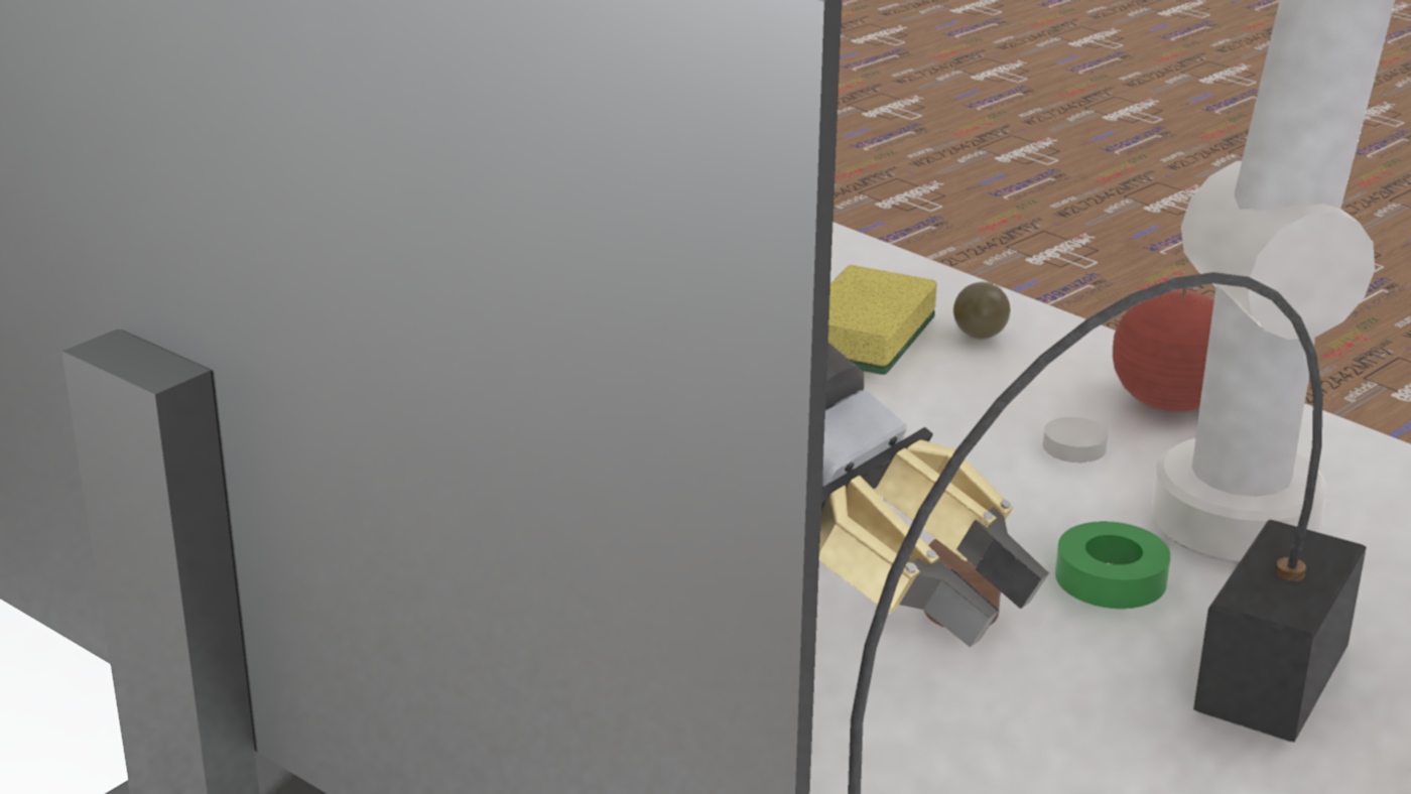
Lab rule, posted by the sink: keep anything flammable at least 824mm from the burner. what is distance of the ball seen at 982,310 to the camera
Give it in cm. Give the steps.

Real span ≈ 3.9 cm
Edges: (952, 310), (1010, 310)
Span in the image = 1010 - 952 = 58 px
Focal length ≈ 2030 px
Distance from the camera = focal length * real span / span in the image = 2030 * 3.9 / 58 = 136.5 cm
